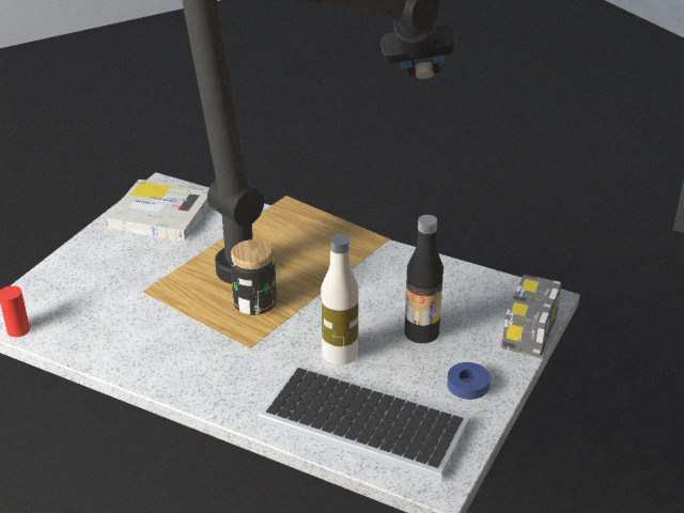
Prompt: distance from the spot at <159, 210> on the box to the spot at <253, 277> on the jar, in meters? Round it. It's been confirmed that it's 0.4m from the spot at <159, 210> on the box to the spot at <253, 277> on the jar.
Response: 0.4m

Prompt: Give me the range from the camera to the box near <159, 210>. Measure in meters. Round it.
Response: 2.2m

